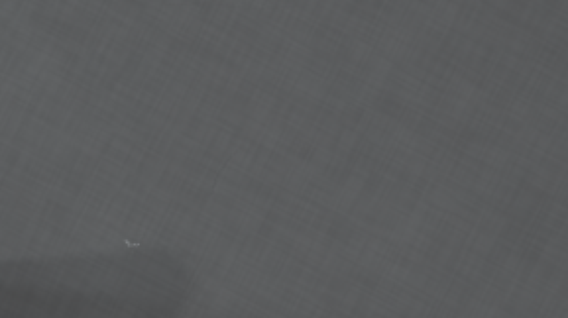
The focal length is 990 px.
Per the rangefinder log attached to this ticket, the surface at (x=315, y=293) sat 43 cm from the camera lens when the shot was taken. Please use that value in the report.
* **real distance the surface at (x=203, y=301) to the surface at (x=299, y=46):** 12 cm.
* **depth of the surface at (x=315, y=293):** 43 cm.
